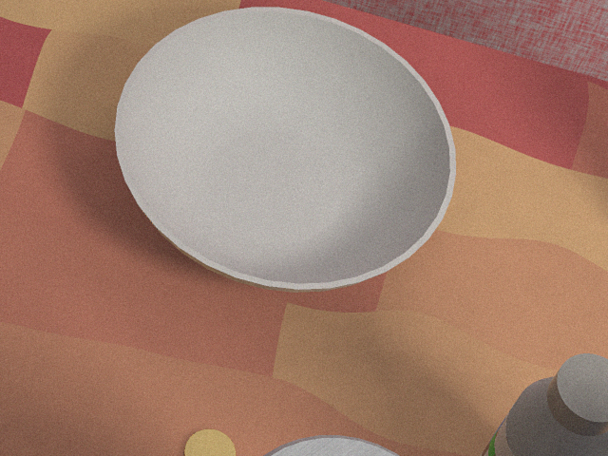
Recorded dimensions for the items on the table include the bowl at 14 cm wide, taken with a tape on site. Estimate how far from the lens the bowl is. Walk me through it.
Physical size ≈ 14.0 cm (your figure)
Endpoints: (117, 150), (454, 150)
Apparent size = 454 - 117 = 337 px
Focal length ≈ 1510 px
Distance from the camera = focal length * physical size / apparent size = 1510 * 14.0 / 337 = 62.7 cm
